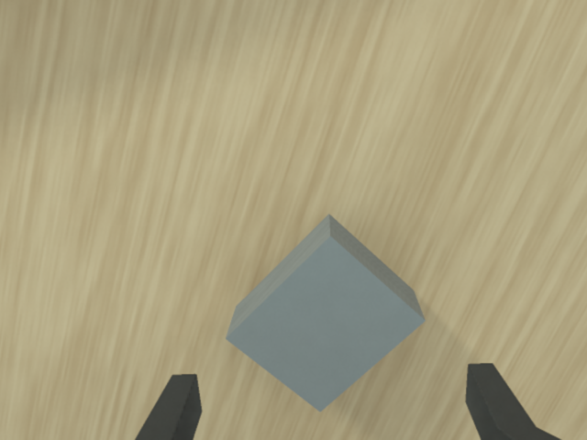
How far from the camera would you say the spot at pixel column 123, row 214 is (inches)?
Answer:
6.6 inches
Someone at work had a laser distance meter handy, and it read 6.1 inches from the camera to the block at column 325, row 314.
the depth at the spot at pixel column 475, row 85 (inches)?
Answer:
5.9 inches
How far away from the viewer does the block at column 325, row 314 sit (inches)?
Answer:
6.1 inches
